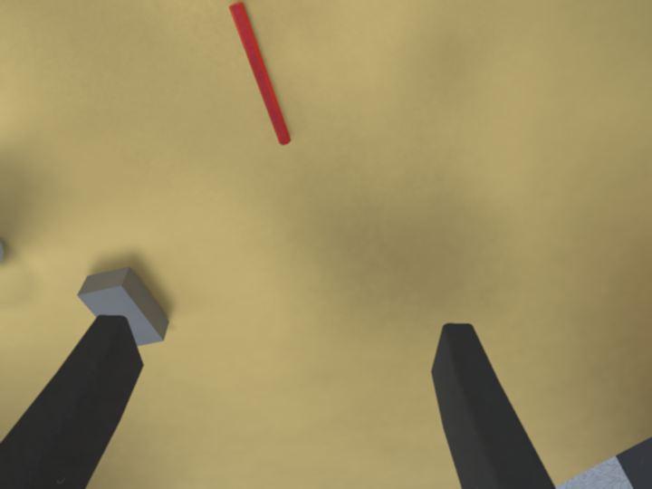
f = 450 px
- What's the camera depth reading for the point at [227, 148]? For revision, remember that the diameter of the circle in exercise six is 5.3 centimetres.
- 27.8 centimetres
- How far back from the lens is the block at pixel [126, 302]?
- 33.2 centimetres
